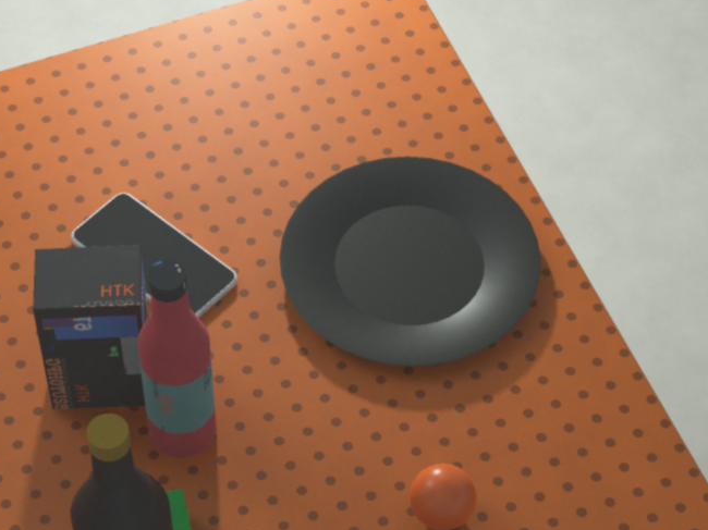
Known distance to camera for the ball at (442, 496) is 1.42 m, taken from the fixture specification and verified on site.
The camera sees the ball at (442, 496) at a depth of 1.42 m.
